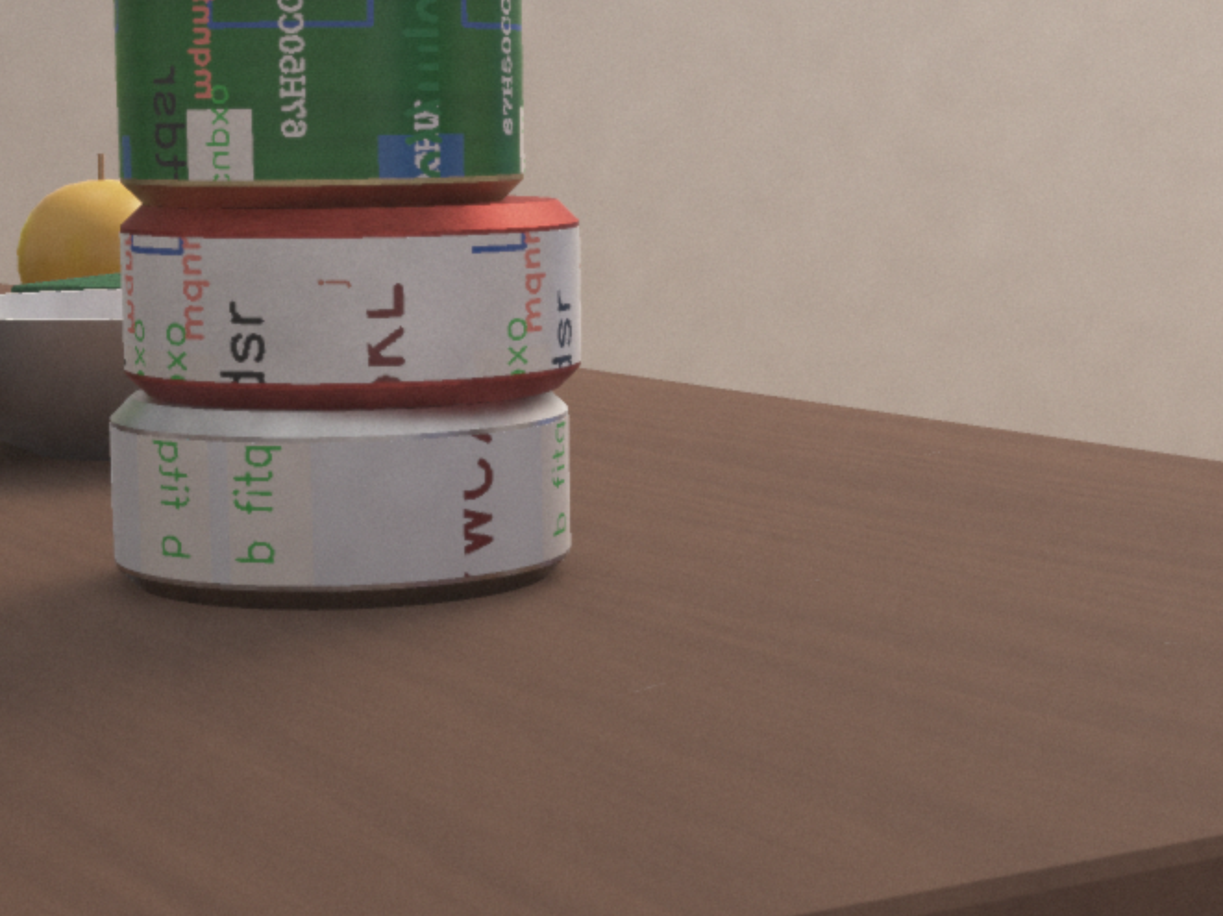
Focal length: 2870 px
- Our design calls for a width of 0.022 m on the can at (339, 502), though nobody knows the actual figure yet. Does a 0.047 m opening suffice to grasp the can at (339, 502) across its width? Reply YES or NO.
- YES
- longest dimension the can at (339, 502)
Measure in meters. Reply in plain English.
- The overall length of the can at (339, 502) works out to 0.082 m.
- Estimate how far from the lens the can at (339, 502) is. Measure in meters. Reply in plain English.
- The can at (339, 502) has a depth from the camera of 0.498 m.
